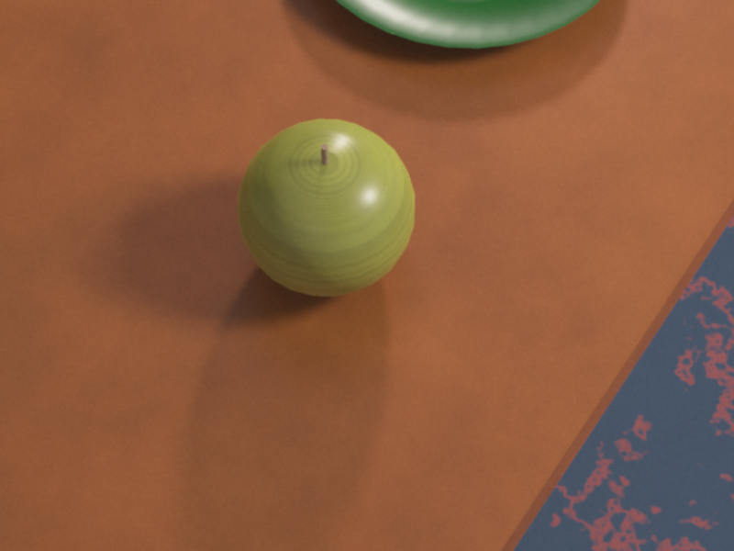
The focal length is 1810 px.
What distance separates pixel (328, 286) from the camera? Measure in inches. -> 27.3 inches
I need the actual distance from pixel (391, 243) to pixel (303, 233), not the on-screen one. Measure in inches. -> 1.4 inches
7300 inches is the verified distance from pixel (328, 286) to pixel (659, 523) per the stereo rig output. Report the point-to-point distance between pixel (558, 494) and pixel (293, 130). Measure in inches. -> 31.9 inches
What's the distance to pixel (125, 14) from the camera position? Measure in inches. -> 31.5 inches
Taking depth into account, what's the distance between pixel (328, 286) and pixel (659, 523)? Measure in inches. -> 7300 inches can't be right. It looks like about 31.8 inches.
